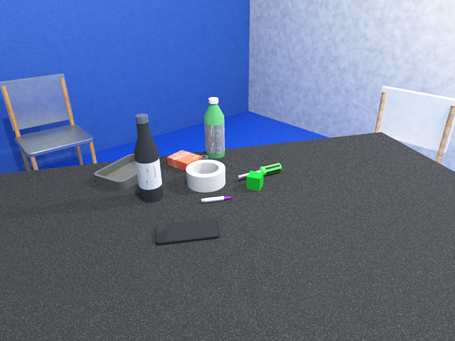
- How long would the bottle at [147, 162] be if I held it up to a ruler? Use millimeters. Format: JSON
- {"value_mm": 235}
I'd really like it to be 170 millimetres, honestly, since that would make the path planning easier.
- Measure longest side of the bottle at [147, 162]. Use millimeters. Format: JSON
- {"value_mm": 235}
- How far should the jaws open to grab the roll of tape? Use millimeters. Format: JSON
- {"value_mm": 107}
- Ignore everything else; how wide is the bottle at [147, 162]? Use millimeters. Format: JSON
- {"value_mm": 58}
